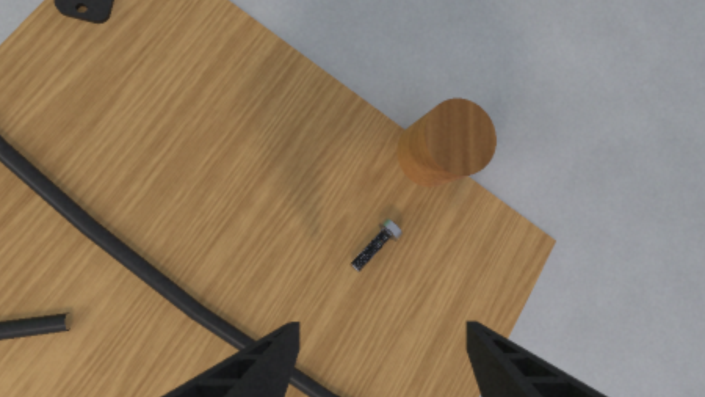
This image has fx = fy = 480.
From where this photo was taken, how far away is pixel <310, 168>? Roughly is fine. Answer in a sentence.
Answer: Along the camera's viewing axis, pixel <310, 168> is 21 centimetres out.
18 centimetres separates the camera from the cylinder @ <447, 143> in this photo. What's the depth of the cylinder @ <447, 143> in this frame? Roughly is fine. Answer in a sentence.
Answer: The depth of the cylinder @ <447, 143> is 18 centimetres.
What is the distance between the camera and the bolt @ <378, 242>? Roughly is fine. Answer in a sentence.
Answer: In camera coordinates, the bolt @ <378, 242> has a depth of 20 centimetres.
